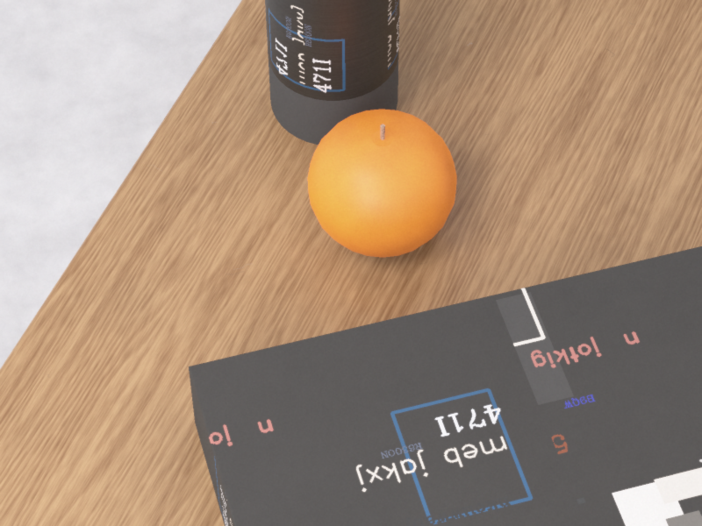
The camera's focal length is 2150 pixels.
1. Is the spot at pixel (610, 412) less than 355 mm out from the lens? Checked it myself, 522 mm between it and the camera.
no
